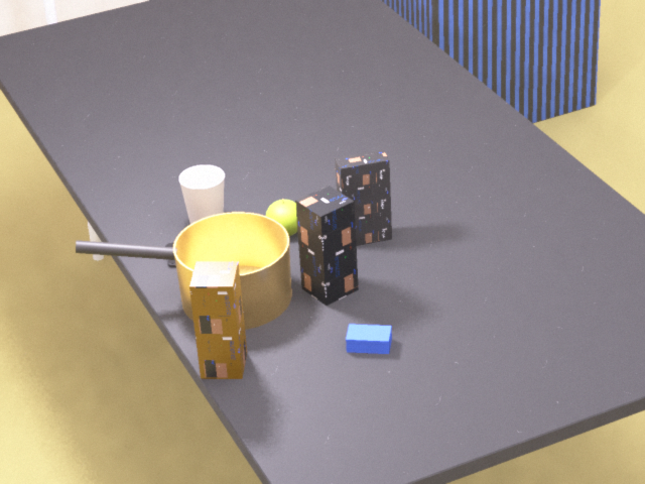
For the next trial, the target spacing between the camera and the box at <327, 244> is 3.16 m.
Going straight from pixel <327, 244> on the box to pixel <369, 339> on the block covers 0.18 m.
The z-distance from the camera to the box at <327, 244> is 2.75 m.
